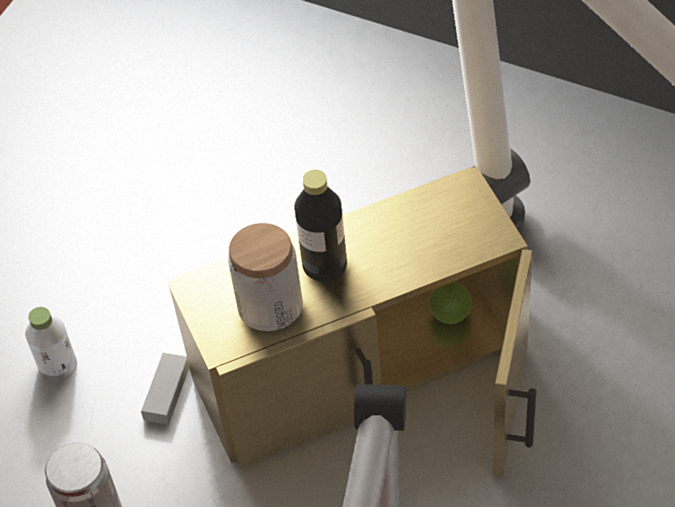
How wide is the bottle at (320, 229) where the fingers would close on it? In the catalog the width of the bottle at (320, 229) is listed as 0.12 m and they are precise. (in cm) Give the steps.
Physical span = 12.0 cm, as given
There's nothing to calculate: the width is 12.0 cm.
